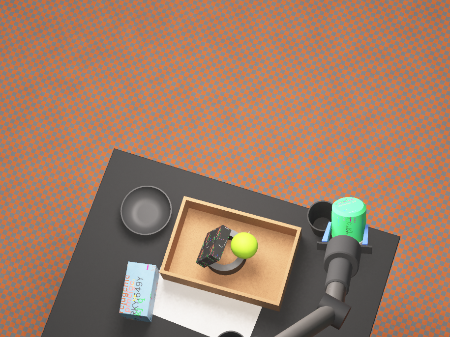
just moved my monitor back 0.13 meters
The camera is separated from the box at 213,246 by 2.7 meters.
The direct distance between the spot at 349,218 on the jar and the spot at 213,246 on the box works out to 0.4 meters.
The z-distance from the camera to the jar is 2.5 meters.
